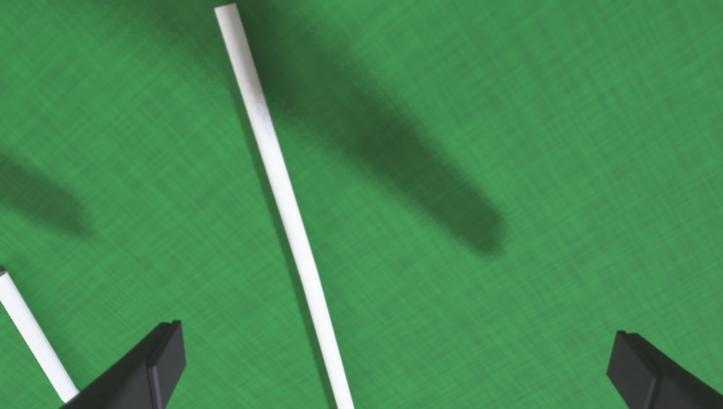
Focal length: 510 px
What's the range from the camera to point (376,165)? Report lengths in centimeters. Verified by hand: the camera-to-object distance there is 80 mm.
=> 8 centimetres
